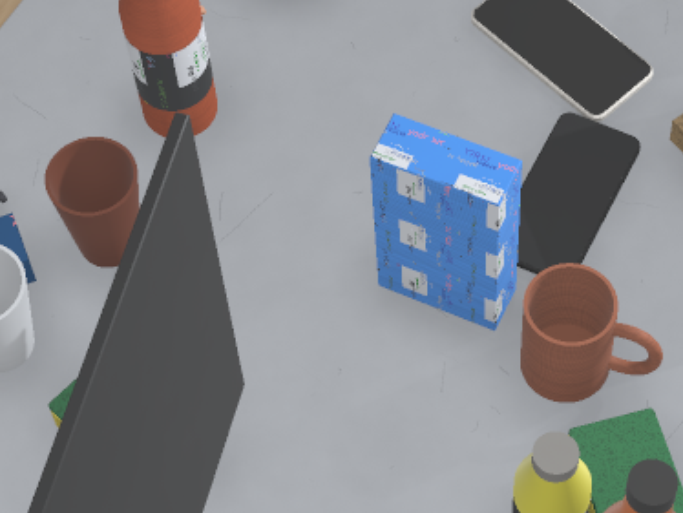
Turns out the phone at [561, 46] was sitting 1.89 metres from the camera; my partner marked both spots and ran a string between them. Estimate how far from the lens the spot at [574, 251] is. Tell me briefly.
Along the camera's viewing axis, the spot at [574, 251] is 1.78 metres out.

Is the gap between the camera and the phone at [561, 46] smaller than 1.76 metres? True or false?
false

